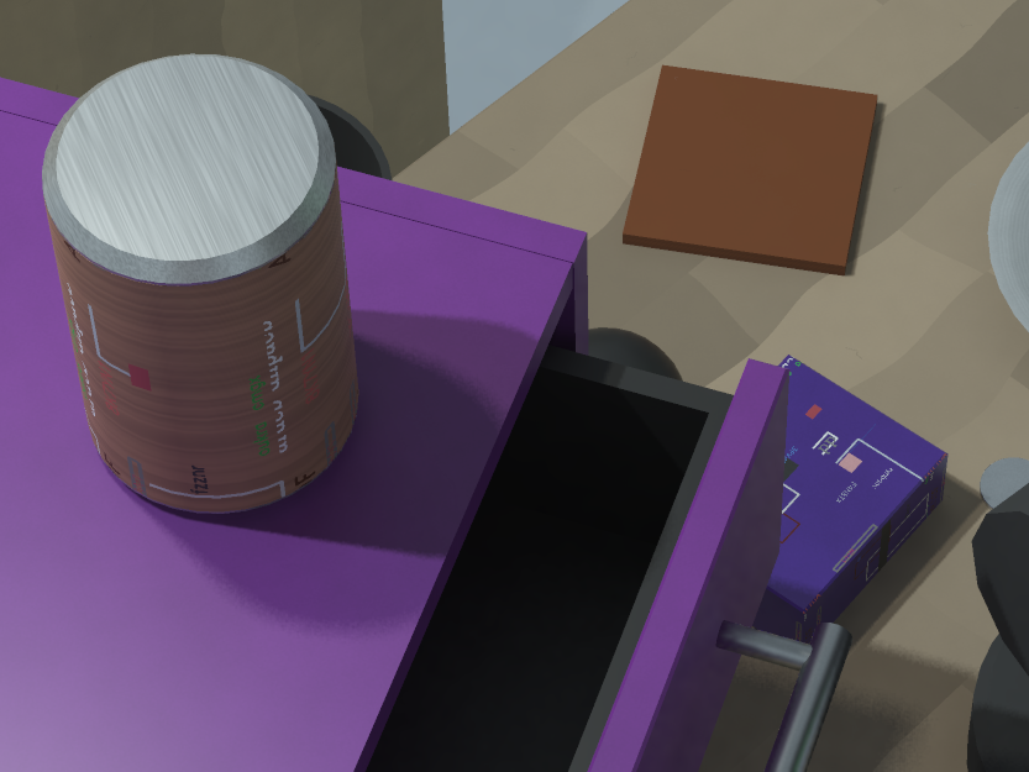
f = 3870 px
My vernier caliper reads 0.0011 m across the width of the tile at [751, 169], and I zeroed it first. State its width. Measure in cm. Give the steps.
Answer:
0.0011 m can't be right, so I'll go by the picture.
Depth: about 138.8 cm
Edge pixels: (642, 153), (862, 185)
Size in the image = sqrt((862 - 642)^2 + (185 - 153)^2) = 222 px
Real size = depth * size in the image / focal length = 138.8 * 222 / 3870 = 8.0 cm
